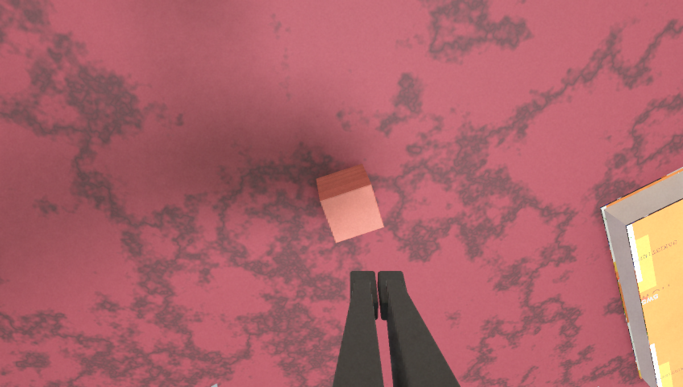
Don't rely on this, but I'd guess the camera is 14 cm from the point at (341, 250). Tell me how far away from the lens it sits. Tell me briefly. It's 25.4 cm away.
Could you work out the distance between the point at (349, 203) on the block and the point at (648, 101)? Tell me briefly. approx 18.4 cm
